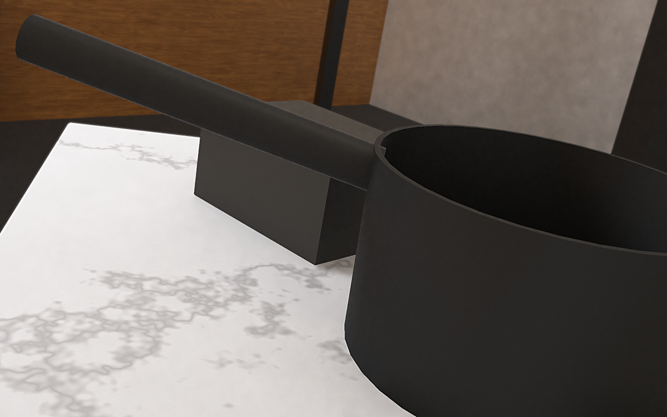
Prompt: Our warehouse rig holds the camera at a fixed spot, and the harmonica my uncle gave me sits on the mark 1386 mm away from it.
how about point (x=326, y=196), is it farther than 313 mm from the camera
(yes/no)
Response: yes

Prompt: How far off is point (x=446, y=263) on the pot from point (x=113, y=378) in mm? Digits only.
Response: 142

